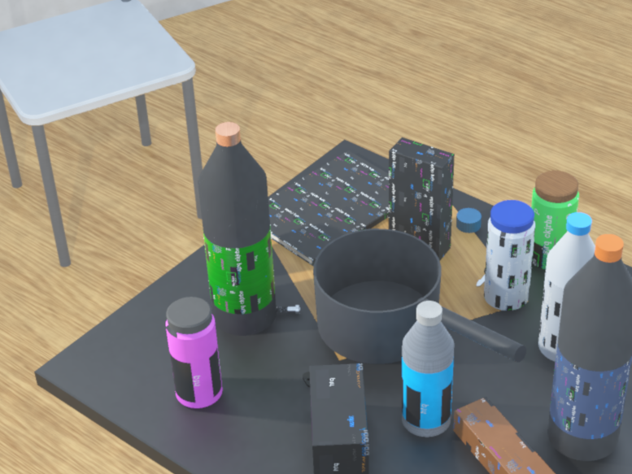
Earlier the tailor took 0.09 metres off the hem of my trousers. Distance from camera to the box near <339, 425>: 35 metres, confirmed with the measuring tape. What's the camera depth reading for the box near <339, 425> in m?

Roughly 1.58 metres. The 35 metres figure must have the wrong number or unit.

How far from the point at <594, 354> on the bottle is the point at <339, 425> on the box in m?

0.31 metres

